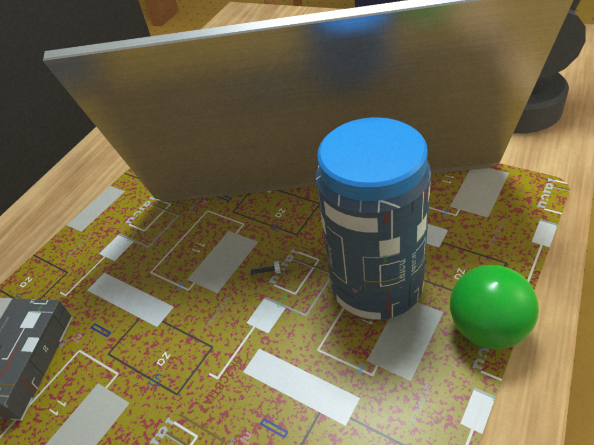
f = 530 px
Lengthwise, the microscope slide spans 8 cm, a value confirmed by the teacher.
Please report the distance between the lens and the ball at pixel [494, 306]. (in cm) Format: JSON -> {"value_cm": 34}
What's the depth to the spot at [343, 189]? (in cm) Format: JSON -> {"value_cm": 31}
